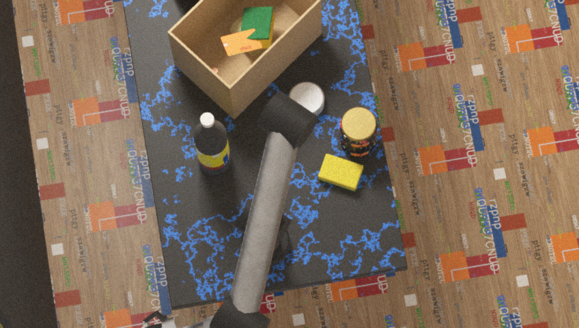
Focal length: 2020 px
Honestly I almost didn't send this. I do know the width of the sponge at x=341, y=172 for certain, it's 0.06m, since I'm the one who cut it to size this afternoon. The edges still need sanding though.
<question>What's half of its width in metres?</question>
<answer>0.03</answer>
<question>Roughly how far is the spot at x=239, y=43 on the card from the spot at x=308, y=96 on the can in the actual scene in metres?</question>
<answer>0.19</answer>
